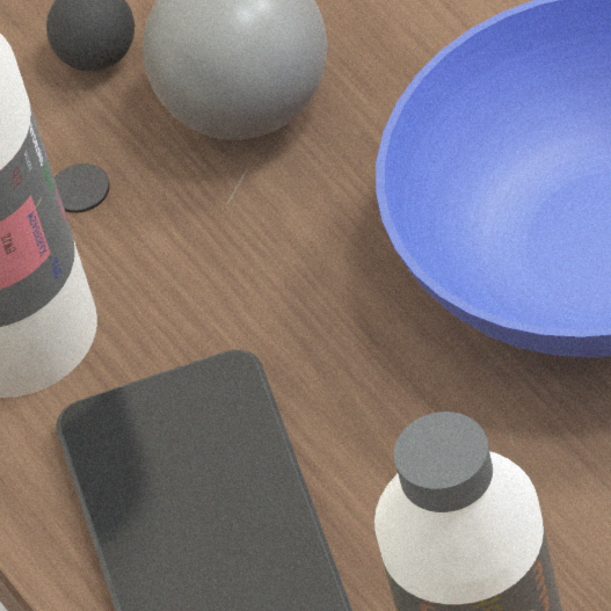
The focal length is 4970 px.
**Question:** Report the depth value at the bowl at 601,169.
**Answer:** about 1.77 meters

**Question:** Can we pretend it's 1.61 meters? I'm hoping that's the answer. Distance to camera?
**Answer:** about 1.77 meters

